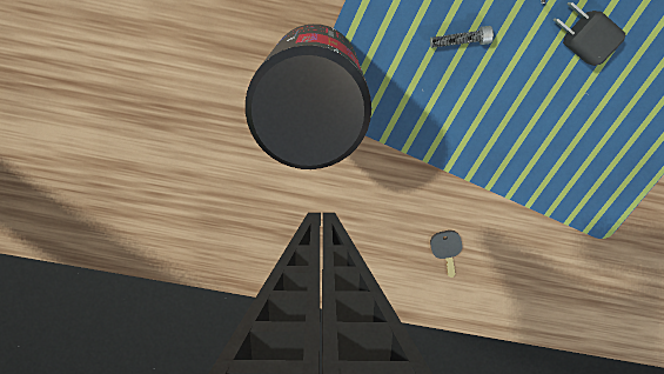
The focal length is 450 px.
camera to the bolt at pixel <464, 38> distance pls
around 324 mm
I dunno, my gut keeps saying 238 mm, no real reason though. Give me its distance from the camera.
around 324 mm
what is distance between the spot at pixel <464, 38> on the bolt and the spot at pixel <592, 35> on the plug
around 85 mm
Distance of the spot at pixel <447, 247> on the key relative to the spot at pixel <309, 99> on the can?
around 233 mm
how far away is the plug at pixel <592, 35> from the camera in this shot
around 315 mm
